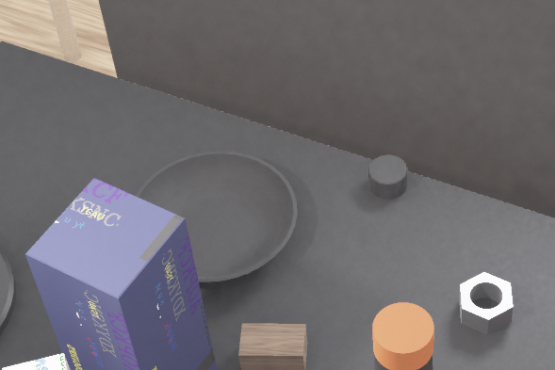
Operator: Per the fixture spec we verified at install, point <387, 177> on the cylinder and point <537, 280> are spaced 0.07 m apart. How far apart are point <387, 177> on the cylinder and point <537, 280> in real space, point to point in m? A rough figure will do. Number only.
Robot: 0.07
